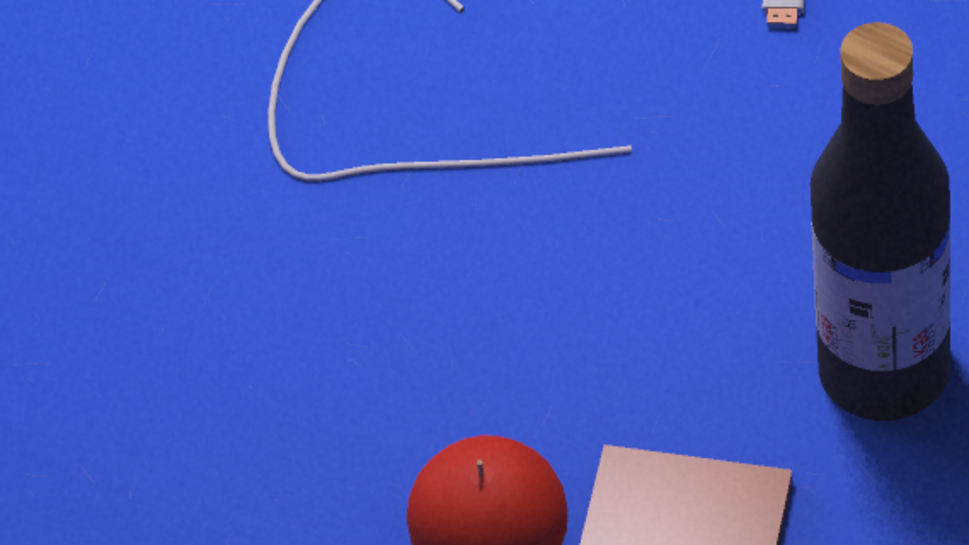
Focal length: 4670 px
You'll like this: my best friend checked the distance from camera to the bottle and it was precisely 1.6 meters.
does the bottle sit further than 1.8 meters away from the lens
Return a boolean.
False
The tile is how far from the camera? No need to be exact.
1.6 meters
